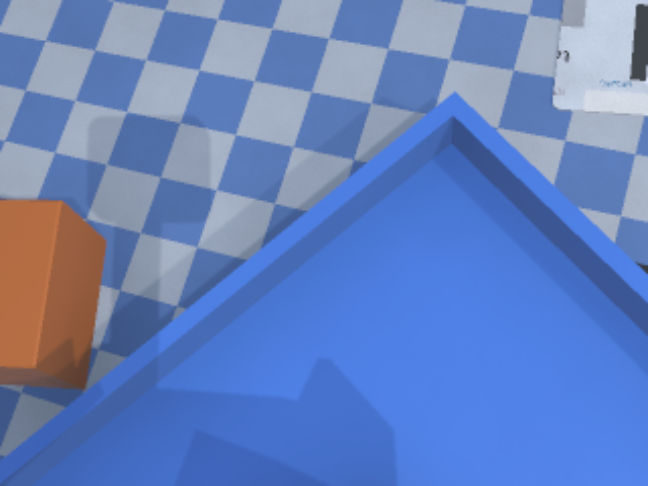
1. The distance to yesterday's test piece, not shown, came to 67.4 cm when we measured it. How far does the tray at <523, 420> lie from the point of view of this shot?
29.3 cm.
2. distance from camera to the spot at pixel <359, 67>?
35.1 cm.
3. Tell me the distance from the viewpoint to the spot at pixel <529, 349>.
30.1 cm.
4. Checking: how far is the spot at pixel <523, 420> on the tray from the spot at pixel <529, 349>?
2.5 cm.
